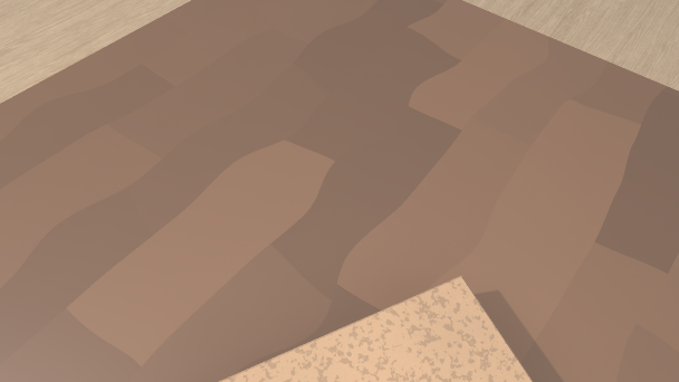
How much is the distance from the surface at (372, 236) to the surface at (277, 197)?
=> Between the surface at (372, 236) and the surface at (277, 197), the distance is 2 inches.
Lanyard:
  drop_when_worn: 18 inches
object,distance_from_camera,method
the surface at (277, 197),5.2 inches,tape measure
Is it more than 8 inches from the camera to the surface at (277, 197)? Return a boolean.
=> False
